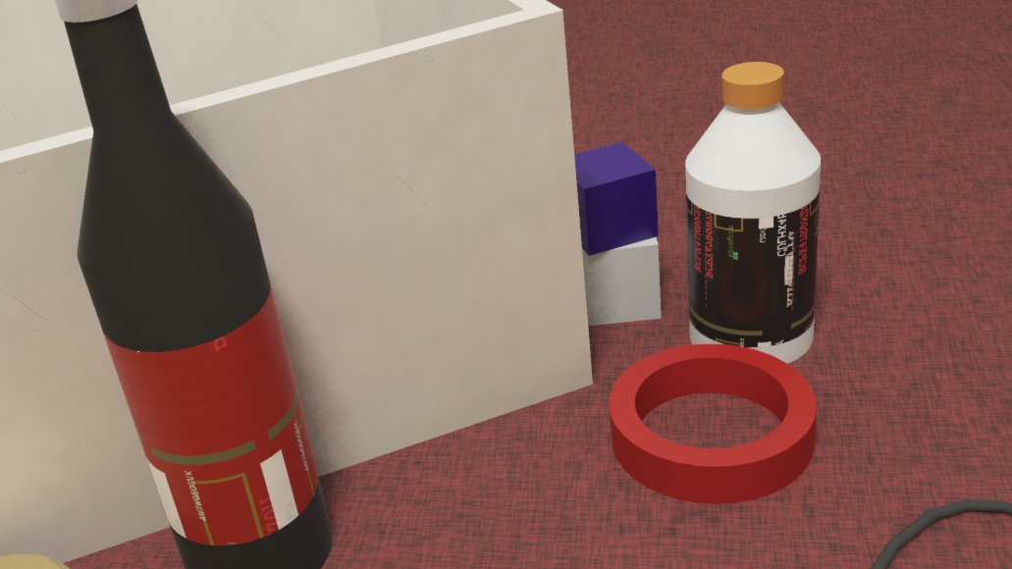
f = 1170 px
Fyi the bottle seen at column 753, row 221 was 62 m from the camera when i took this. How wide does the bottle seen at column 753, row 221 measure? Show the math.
62 m can't be right, so I'll go by the picture.
Distance from the camera ≈ 62.0 cm
Edge pixels: (686, 212), (818, 212)
Apparent size = 818 − 686 = 132 px
Actual size = distance from the camera × apparent size / focal length = 62.0 × 132 / 1170 = 7.0 cm
